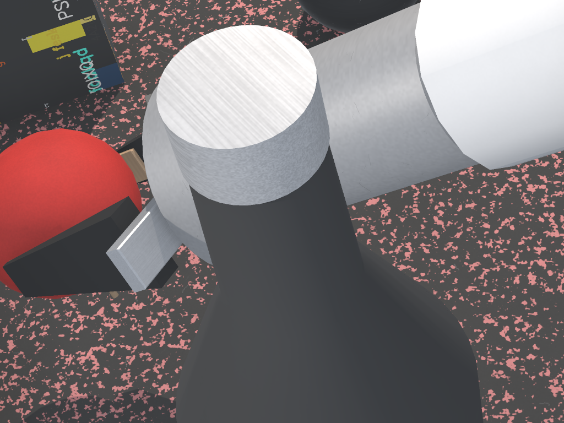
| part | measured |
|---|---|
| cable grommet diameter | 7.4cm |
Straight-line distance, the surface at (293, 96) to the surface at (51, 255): 23.4cm.
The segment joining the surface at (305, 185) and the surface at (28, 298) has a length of 36.9cm.
